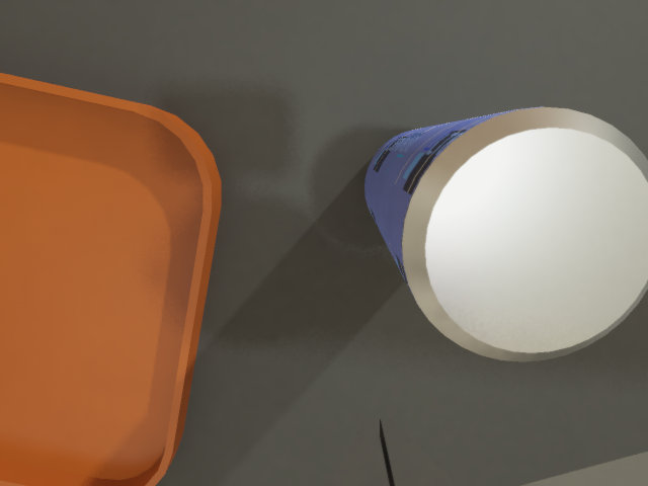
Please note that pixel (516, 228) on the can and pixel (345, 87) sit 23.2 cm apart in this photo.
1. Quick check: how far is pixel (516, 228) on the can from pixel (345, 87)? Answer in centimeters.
23.2 cm
